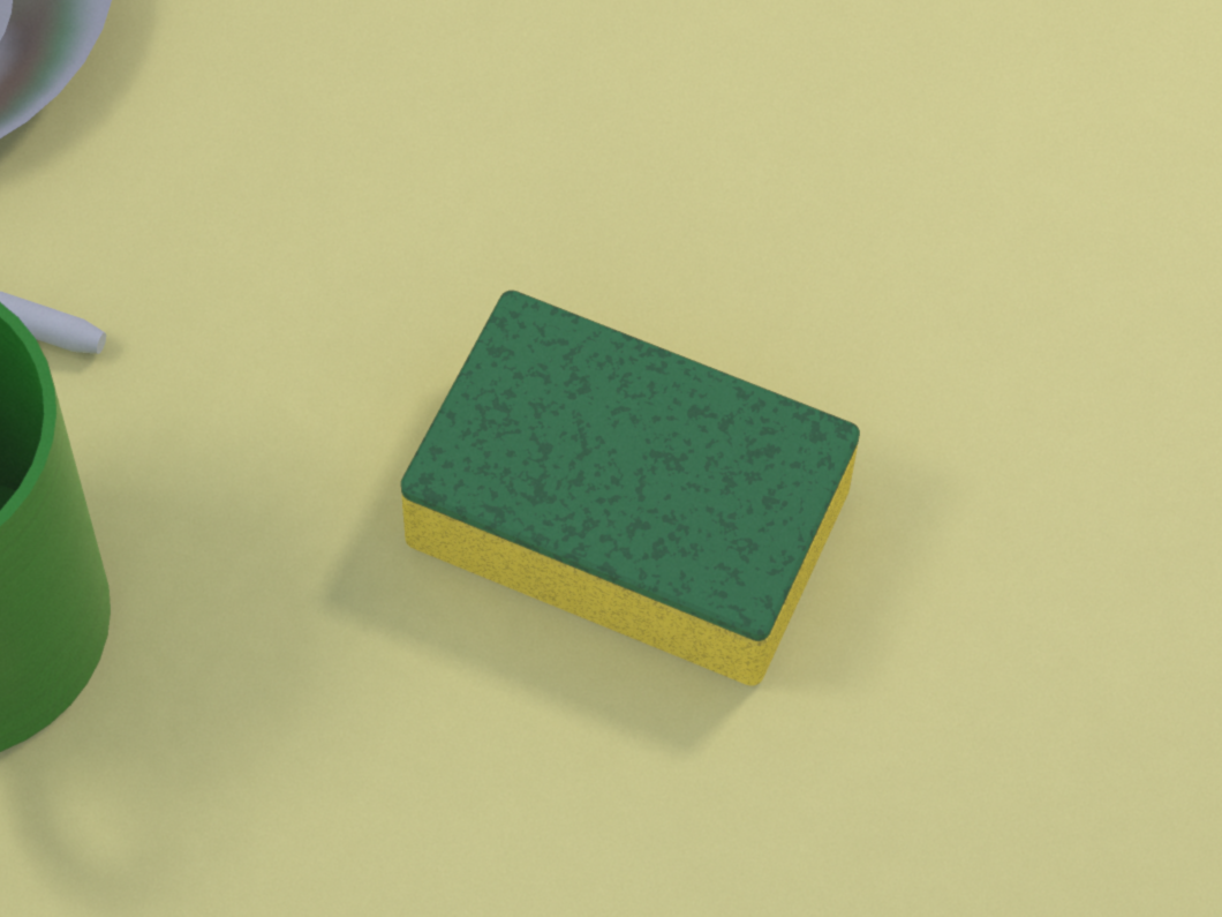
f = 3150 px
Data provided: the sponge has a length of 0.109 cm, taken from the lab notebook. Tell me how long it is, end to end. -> 0.109 cm can't be right. It looks like about 0.109 m.
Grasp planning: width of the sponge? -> 0.076 m
